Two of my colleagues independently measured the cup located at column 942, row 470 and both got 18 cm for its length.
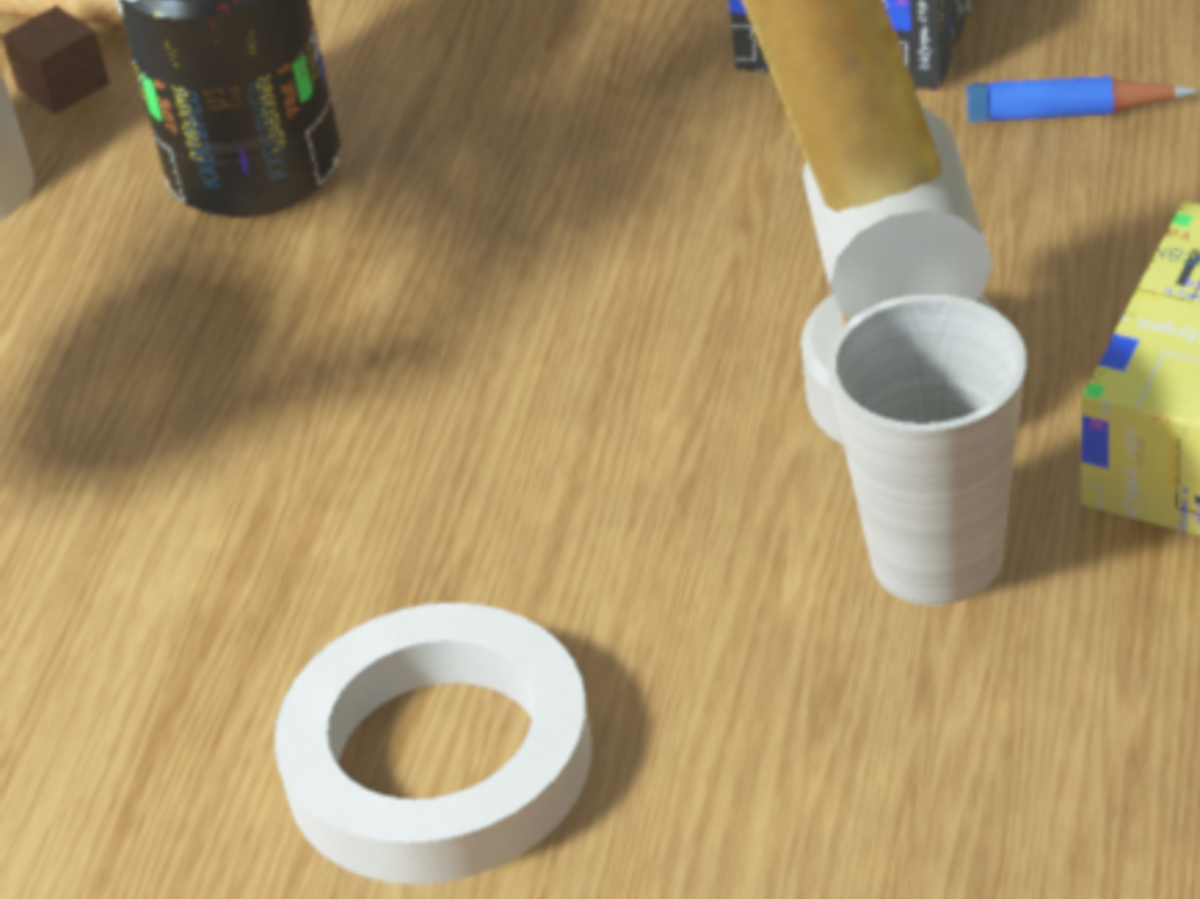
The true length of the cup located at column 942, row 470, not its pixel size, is 18 cm.
